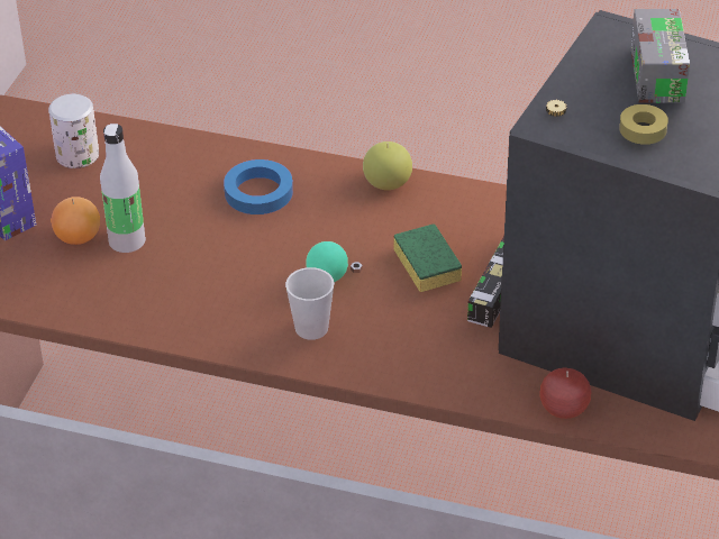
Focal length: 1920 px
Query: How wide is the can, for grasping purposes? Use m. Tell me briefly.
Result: The can: about 0.07m.
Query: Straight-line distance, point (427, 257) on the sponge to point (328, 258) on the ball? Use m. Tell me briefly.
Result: 0.16m or so.
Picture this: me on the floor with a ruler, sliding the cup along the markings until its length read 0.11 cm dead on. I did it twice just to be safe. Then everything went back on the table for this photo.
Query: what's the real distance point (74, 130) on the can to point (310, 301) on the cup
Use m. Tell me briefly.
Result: Estimated: 0.59m.
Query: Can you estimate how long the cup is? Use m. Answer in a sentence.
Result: That 0.11 cm doesn't fit this picture. I'd estimate 0.11m.
